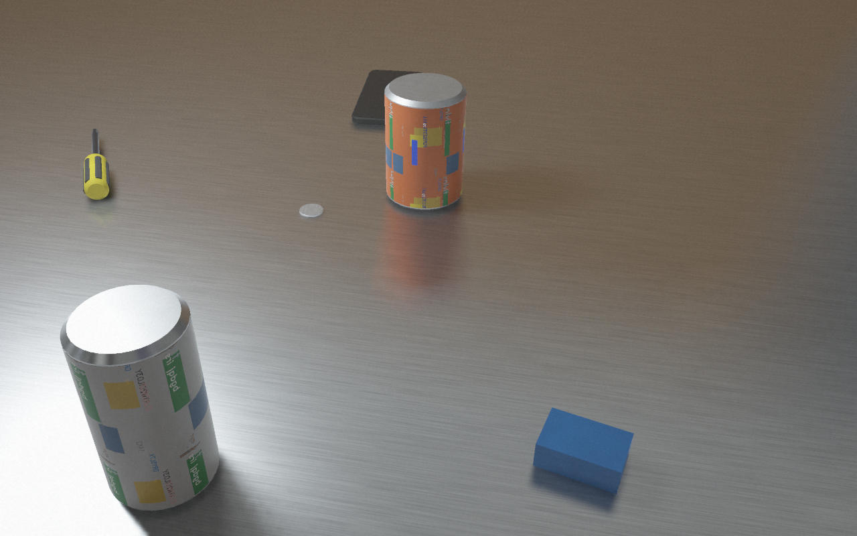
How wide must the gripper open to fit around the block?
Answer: Width-wise, the block comes in at 0.05m.
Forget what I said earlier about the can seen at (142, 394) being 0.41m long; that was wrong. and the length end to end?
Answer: The true length of the can seen at (142, 394), not its pixel size, is 0.13m.
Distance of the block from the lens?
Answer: In camera coordinates, the block has a depth of 0.48m.
